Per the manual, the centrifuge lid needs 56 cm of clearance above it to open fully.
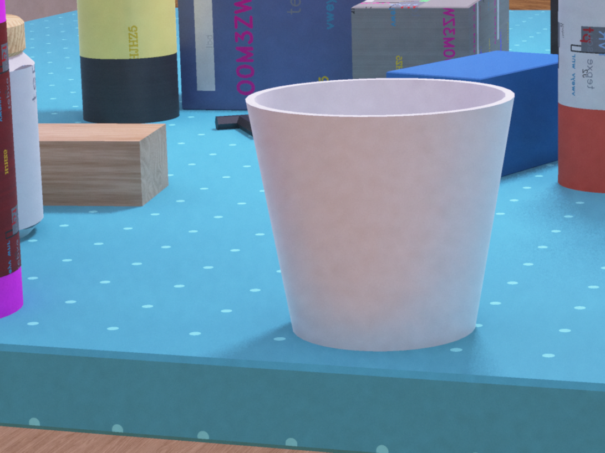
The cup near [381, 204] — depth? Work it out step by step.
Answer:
Real size ≈ 7.6 cm
Endpoints: (269, 214), (494, 214)
Size in pixels = 494 − 269 = 225 px
Focal length ≈ 1790 px
Distance = focal length × real size / size in pixels = 1790 × 7.6 / 225 = 60.5 cm
